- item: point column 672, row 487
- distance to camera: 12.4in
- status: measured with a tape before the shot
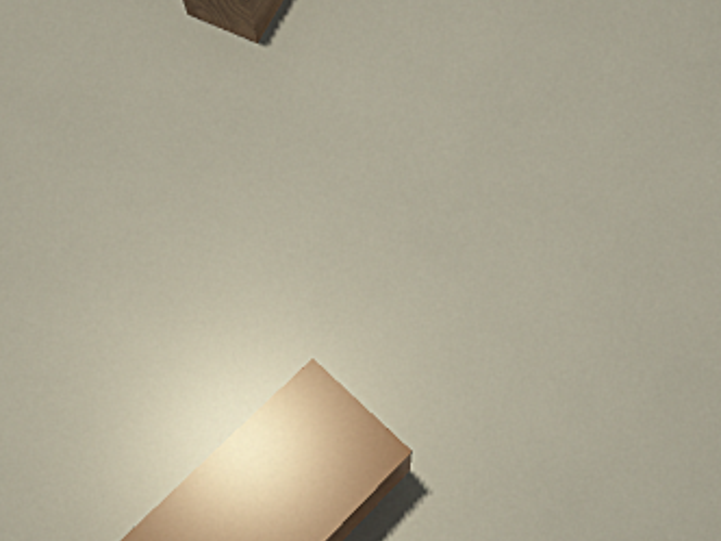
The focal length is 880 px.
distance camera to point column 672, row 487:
12.4in.
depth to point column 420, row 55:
15.5in.
